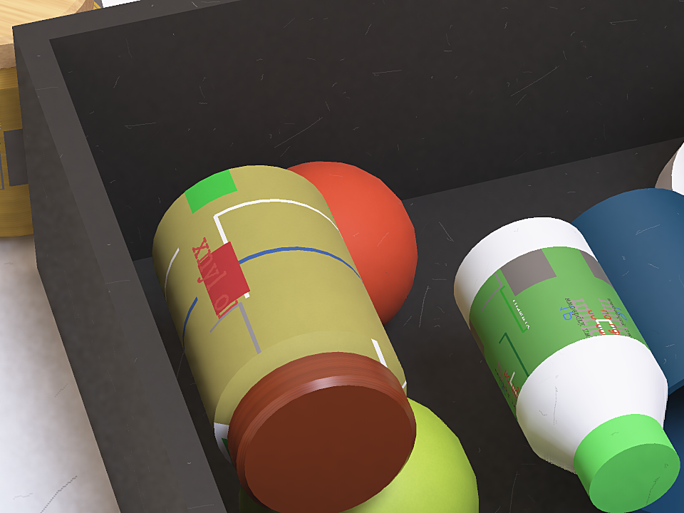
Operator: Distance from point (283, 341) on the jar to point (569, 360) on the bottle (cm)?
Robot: About 9.6 centimetres apart.
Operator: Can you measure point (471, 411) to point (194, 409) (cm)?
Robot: I'd say 9.8 centimetres.
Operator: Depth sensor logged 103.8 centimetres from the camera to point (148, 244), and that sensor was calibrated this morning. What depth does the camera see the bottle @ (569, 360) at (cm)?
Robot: The camera is 86.2 centimetres from the bottle @ (569, 360).
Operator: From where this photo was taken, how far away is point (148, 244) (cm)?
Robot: According to the information above, 103.8 centimetres.
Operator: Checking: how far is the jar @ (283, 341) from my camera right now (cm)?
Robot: The camera is 82 centimetres from the jar @ (283, 341).
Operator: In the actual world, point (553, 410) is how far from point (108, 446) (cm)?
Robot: It comes to 17.9 centimetres.
